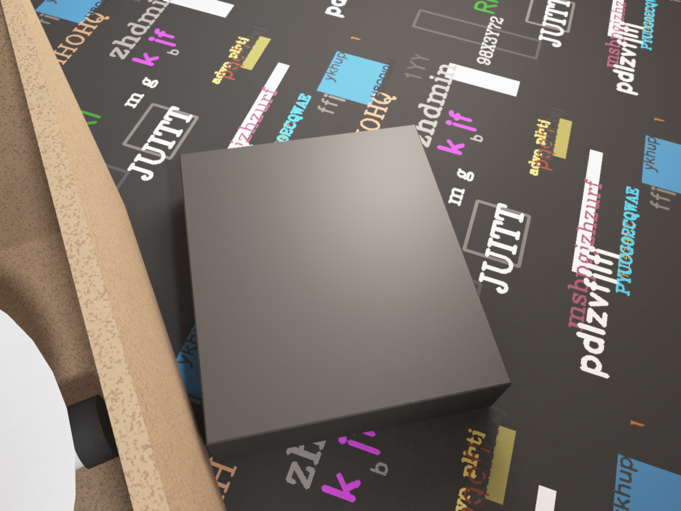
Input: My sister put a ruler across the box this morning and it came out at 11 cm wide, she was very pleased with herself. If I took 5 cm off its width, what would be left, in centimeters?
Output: 6 cm.
